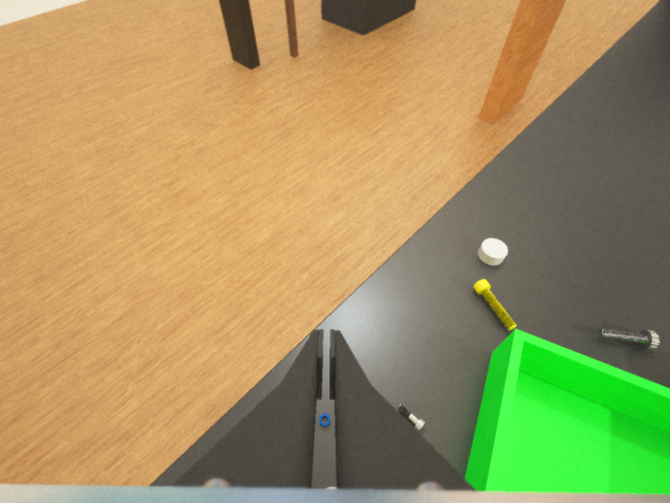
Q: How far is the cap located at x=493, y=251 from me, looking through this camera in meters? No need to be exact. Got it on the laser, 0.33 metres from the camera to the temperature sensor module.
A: That's 0.41 metres.
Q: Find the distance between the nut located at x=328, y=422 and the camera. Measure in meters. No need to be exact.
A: About 0.32 metres.
